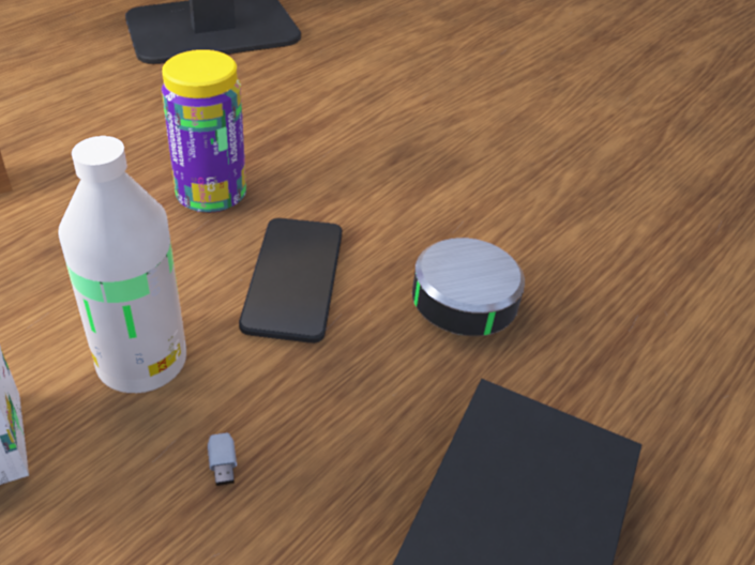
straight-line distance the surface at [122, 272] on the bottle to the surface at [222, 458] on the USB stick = 139 mm
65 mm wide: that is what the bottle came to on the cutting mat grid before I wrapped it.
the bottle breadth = 65 mm
